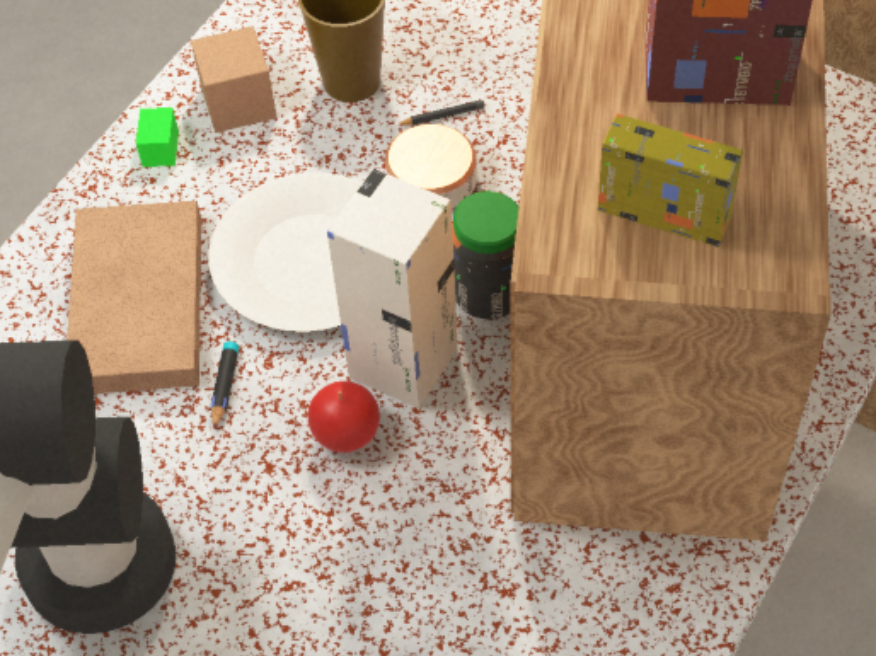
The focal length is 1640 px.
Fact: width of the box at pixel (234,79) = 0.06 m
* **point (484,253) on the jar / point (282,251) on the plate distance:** 0.21 m
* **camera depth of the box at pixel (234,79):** 1.42 m
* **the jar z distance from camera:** 1.28 m
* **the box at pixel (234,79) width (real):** 0.06 m
